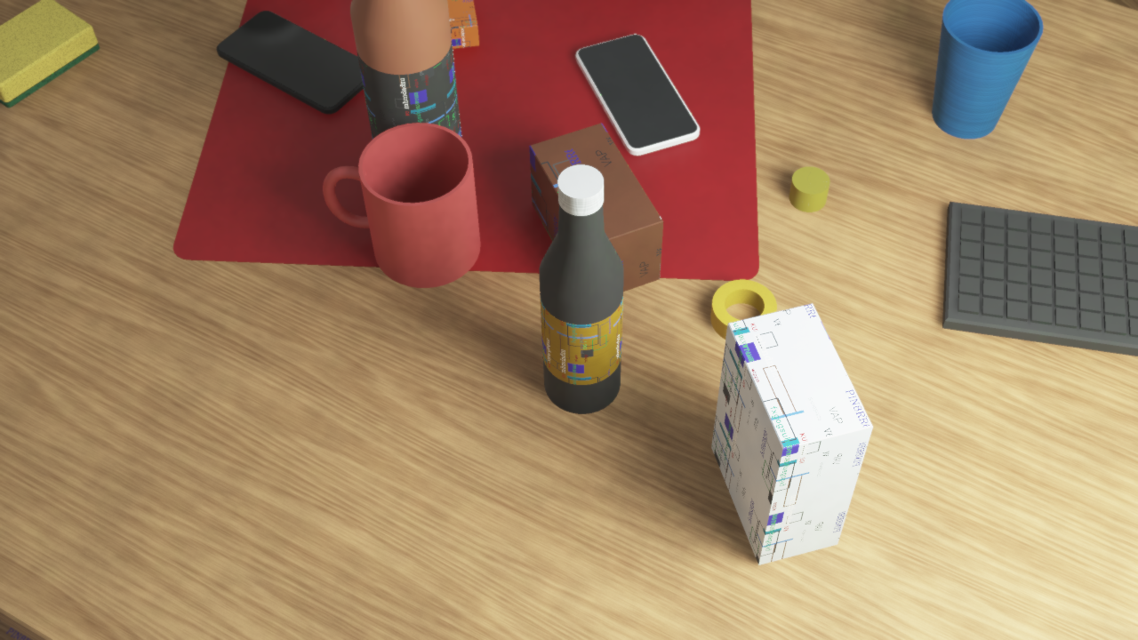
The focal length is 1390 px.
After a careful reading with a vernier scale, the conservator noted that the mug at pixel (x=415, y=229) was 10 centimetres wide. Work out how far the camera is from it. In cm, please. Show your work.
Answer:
Physical size ≈ 10.0 cm (from the question)
Edge pixels: (372, 241), (472, 166)
Size in the image = √((472 - 372)² + (241 - 166)²) = 125 px
Distance from the camera = focal length × physical size / size in the image = 1390 × 10.0 / 125 = 111.2 cm
